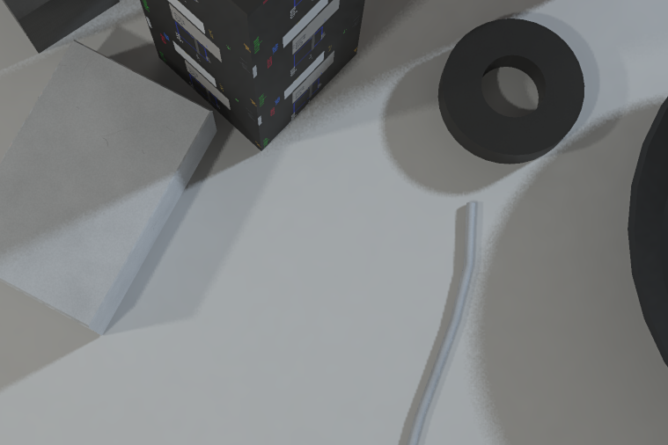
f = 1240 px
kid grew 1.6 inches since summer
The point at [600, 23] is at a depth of 25 inches.
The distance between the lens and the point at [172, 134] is 23 inches.
